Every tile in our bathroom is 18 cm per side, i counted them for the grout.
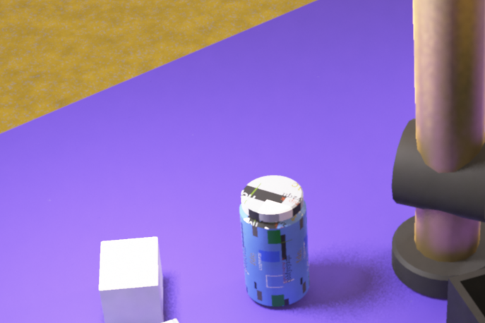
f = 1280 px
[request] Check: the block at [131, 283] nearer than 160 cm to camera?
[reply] Yes
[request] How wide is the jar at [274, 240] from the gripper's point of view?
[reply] 7 cm
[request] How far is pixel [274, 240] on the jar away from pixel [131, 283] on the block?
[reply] 16 cm
